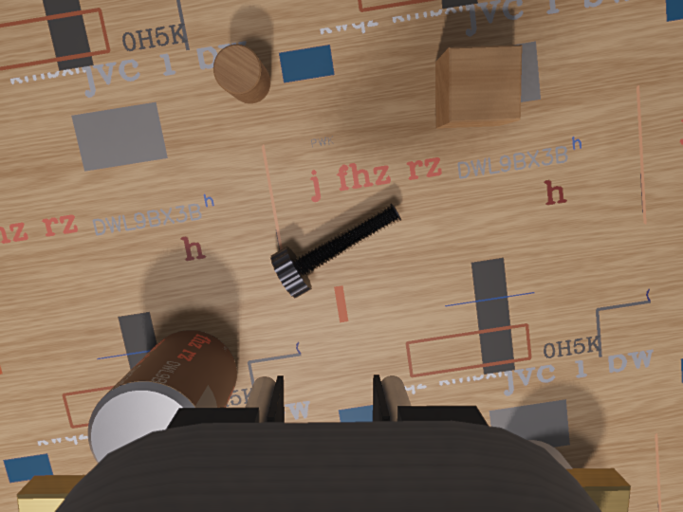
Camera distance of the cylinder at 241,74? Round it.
33cm
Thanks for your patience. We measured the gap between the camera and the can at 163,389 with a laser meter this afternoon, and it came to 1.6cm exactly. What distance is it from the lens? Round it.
That 1.6cm doesn't fit this picture. I'd estimate 31cm.
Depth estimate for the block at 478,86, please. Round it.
34cm
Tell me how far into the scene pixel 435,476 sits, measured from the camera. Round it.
6cm
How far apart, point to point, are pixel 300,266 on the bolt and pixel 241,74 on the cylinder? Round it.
14cm
